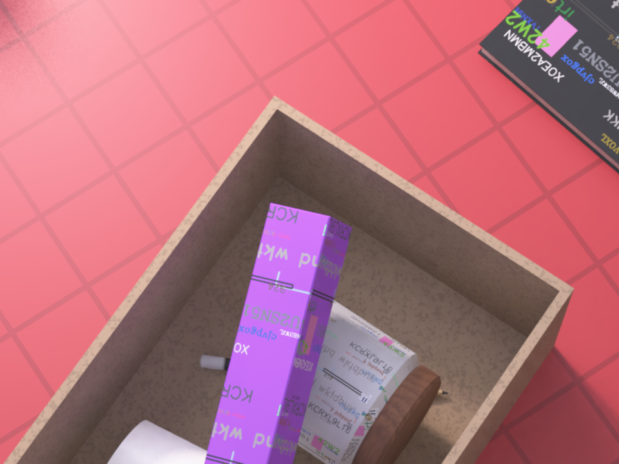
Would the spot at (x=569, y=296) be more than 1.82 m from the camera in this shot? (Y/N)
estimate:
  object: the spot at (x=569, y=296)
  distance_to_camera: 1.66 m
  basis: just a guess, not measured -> N
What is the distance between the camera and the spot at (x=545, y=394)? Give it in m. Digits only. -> 1.54
